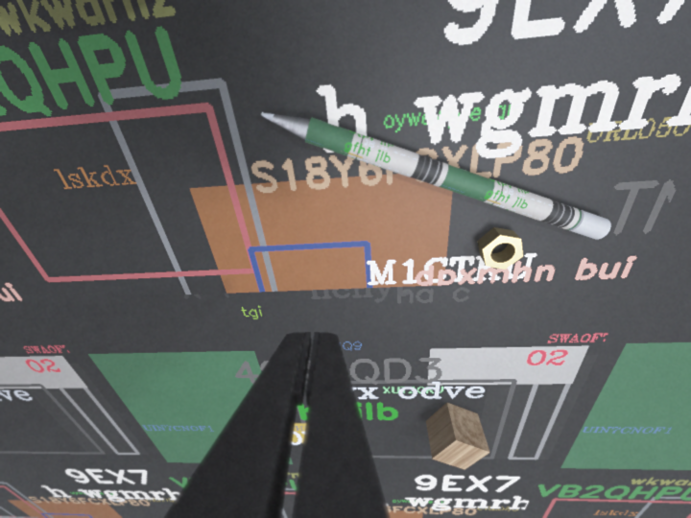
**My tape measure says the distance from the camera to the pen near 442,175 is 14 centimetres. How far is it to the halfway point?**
7 centimetres

